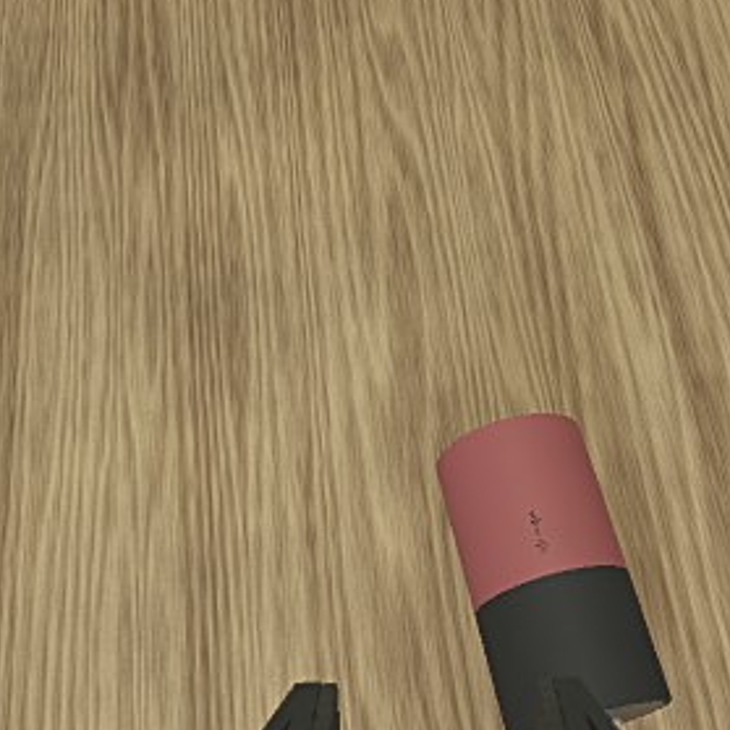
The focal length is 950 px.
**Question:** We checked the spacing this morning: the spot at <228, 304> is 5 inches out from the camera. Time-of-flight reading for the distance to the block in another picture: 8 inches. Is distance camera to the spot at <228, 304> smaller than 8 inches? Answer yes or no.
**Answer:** yes

